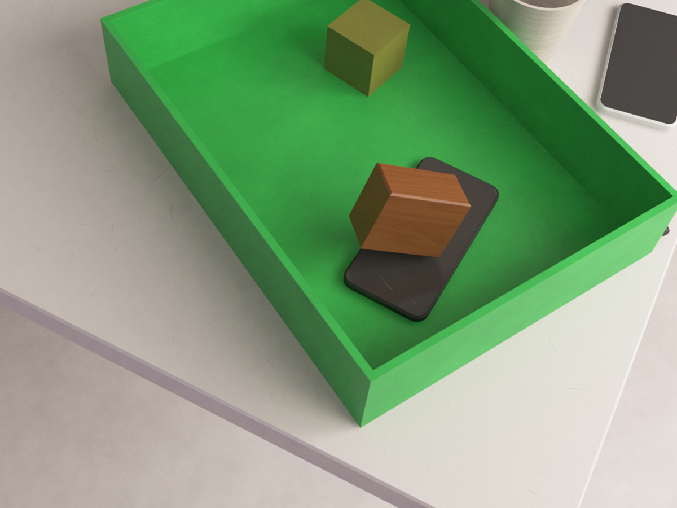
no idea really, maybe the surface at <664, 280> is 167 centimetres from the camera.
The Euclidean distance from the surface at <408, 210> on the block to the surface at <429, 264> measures 7 centimetres.
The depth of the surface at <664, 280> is 163 centimetres.
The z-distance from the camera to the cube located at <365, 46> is 85 centimetres.
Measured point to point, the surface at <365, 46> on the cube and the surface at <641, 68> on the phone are 28 centimetres apart.
